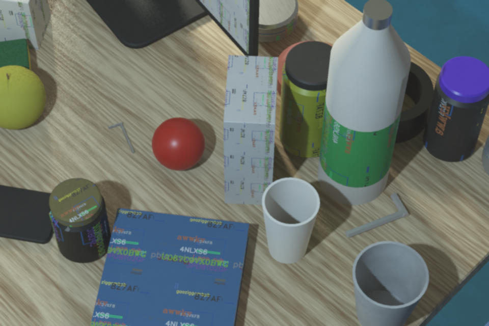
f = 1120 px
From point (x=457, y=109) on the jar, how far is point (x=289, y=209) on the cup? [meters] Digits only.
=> 0.23
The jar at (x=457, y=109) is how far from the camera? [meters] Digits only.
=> 1.33
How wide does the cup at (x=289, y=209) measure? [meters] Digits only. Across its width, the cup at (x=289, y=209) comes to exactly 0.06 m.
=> 0.06
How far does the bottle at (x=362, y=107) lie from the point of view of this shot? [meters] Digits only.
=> 1.21
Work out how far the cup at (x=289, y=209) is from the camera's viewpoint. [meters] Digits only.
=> 1.32
